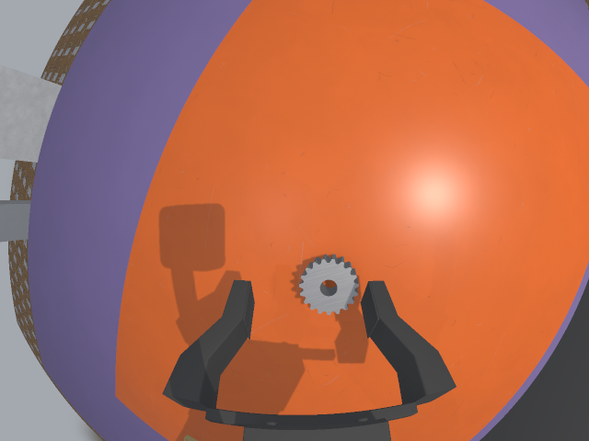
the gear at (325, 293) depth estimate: 0.149 m
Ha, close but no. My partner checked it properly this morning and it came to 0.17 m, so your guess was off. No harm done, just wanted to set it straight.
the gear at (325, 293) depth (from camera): 0.17 m
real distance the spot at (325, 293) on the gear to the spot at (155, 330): 0.202 m
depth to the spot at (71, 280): 0.265 m
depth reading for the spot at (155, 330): 0.226 m
